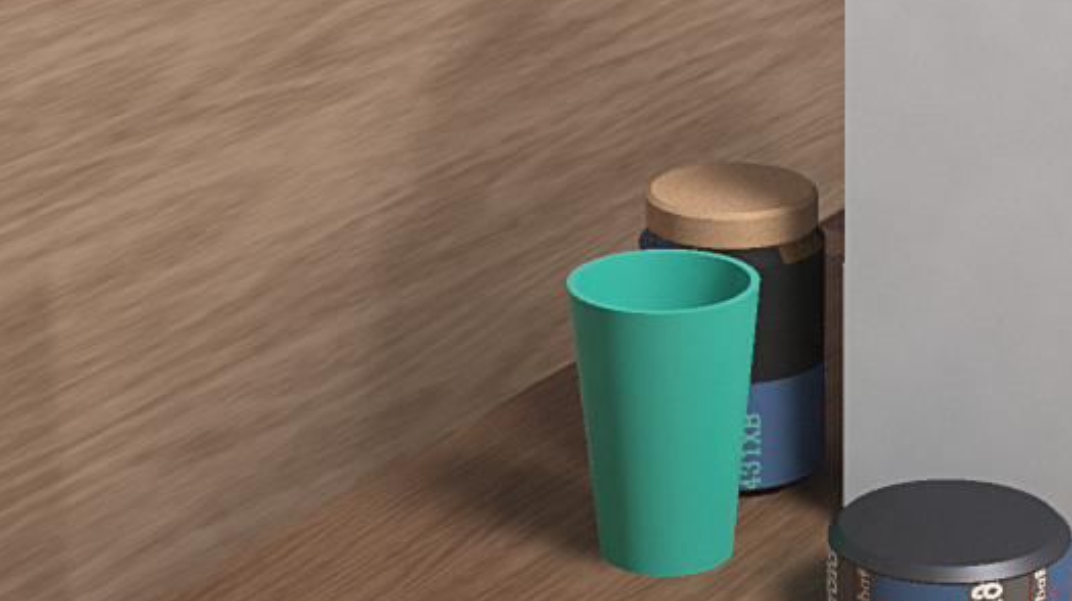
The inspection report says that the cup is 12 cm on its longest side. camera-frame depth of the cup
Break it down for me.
Physical span ≈ 12.0 cm (from the question)
Opposite edges: (662, 250), (662, 575)
Apparent span = 575 - 250 = 325 px
Focal length ≈ 3790 px
Depth = focal length × physical span / apparent span = 3790 × 12.0 / 325 = 139.9 cm
